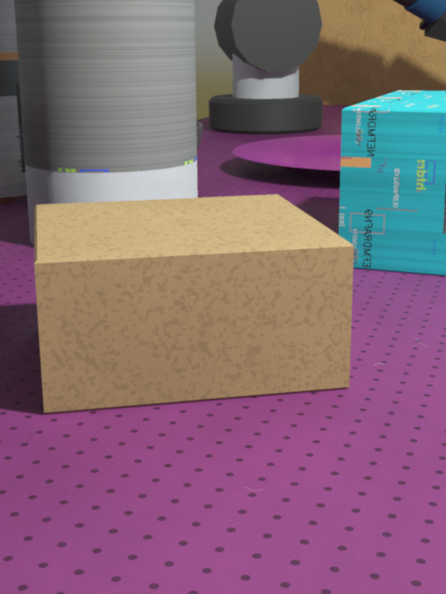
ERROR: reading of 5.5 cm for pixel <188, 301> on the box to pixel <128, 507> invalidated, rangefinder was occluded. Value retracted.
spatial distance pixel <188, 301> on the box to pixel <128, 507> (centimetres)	6.8
